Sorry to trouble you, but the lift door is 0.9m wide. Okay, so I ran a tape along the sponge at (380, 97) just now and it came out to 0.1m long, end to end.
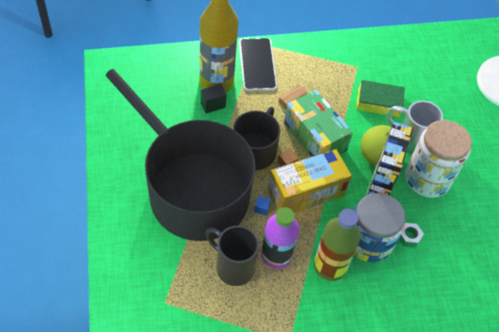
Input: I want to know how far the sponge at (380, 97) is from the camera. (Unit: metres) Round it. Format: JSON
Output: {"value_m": 1.6}
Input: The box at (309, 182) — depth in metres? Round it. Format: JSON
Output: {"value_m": 1.4}
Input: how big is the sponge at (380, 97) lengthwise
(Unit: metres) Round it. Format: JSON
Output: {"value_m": 0.1}
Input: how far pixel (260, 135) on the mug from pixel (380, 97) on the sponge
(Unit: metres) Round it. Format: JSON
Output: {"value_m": 0.3}
